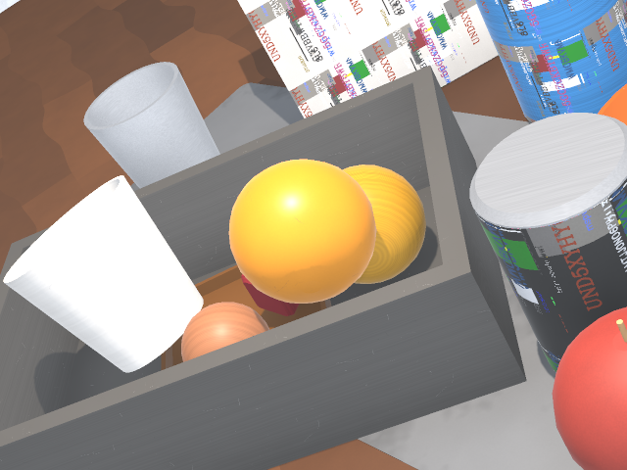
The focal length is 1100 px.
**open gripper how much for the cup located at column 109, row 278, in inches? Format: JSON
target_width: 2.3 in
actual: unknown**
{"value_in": 2.8}

